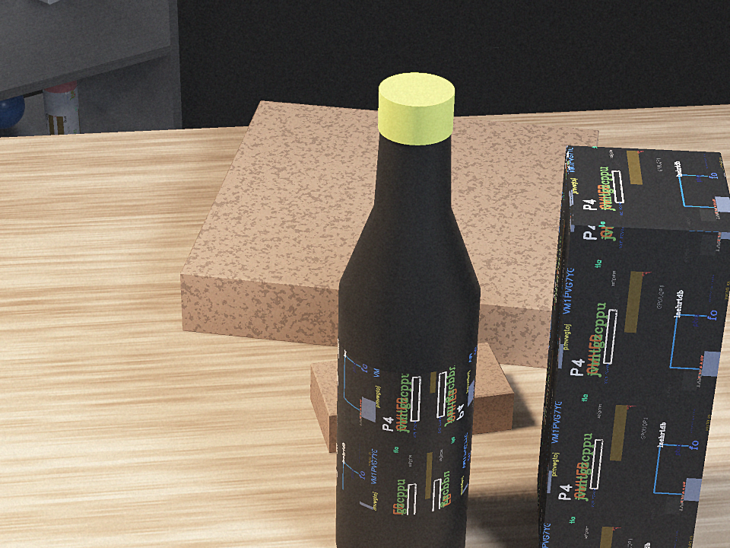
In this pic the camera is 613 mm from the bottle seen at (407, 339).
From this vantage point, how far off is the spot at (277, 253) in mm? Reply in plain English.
The distance from the camera to the spot at (277, 253) is 810 mm.

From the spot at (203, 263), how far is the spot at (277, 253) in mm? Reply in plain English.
Measured in 3D, the distance from the spot at (203, 263) to the spot at (277, 253) is 34 mm.

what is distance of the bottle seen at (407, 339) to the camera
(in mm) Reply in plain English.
The depth of the bottle seen at (407, 339) is 613 mm.

